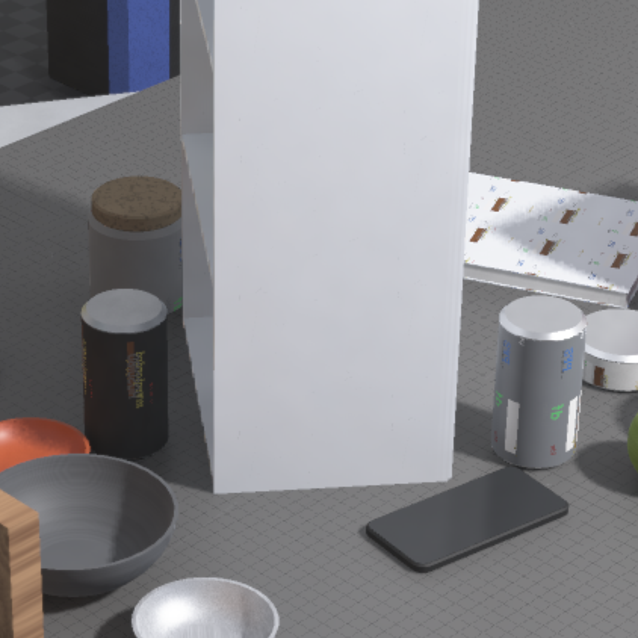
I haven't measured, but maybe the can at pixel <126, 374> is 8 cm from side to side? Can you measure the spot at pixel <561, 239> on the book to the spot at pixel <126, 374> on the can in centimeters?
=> 51
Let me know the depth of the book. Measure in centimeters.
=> 232
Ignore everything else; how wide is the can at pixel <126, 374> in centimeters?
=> 6
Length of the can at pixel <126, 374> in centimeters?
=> 13
